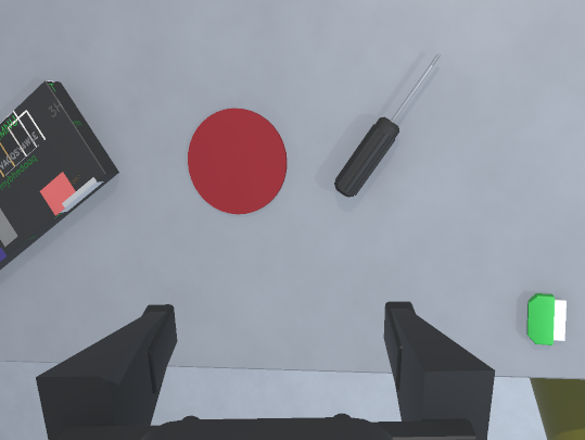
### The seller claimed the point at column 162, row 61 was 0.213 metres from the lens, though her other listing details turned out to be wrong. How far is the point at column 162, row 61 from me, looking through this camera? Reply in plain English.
Maybe 0.49 metres.

